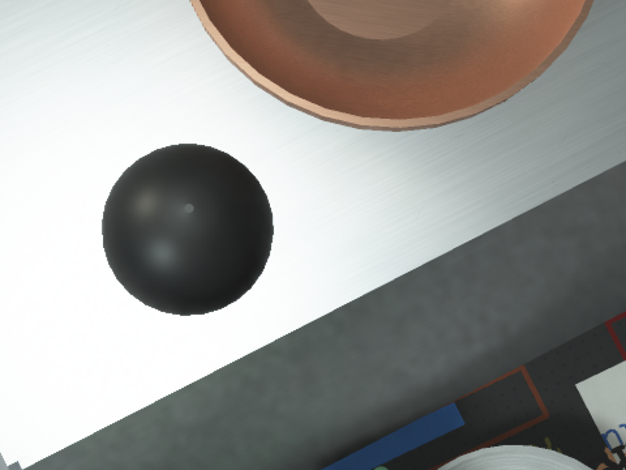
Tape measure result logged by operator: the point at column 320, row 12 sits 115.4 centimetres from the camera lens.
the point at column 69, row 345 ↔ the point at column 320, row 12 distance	18.7 centimetres
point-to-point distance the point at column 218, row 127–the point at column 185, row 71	3 centimetres
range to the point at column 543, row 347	169.7 centimetres
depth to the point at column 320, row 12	115.4 centimetres
